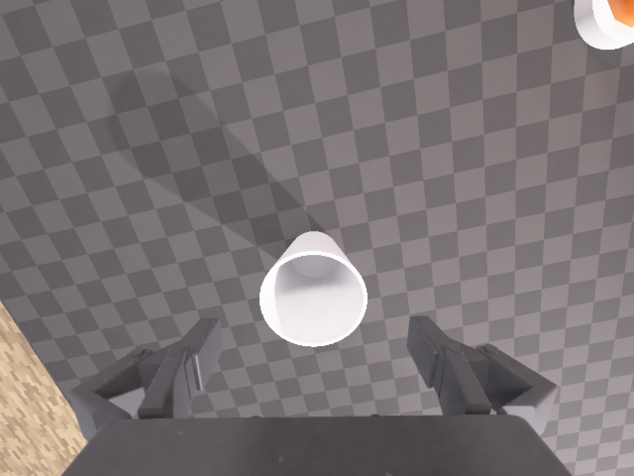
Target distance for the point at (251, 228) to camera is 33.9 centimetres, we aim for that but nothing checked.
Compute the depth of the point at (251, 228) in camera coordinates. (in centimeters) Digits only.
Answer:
30.3
